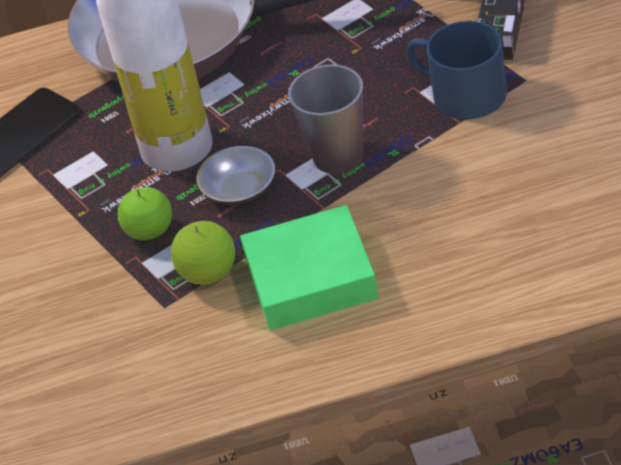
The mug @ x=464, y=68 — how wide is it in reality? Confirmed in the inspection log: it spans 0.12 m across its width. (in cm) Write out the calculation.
Physical span = 12.0 cm (from the question)
Answer: 12.0 cm
